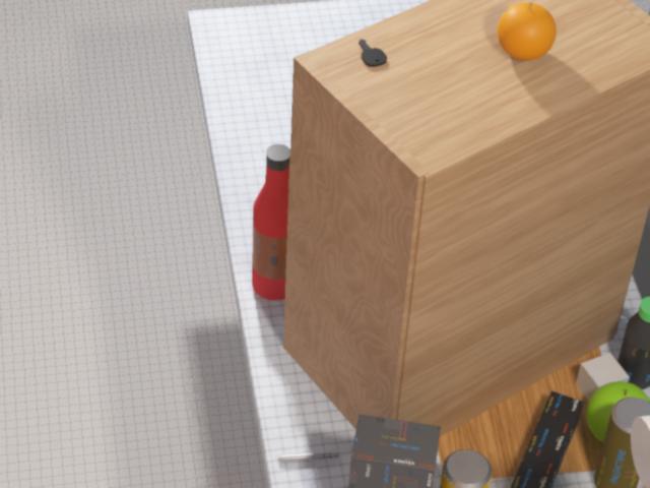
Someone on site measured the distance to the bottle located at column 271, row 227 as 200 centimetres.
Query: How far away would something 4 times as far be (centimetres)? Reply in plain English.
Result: It works out to 800 centimetres.
